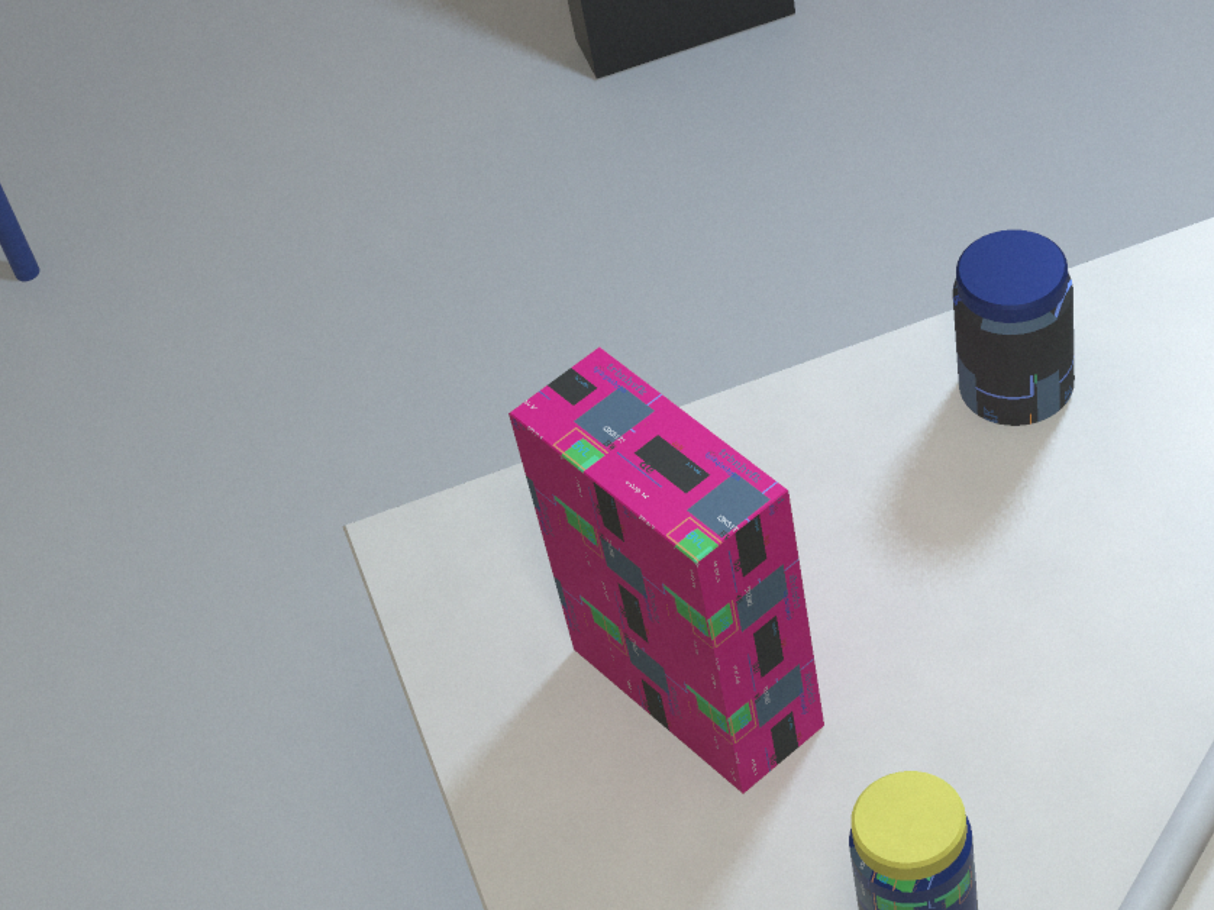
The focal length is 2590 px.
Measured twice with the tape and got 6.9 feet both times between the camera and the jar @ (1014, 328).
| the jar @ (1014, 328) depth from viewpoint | 6.9 feet |
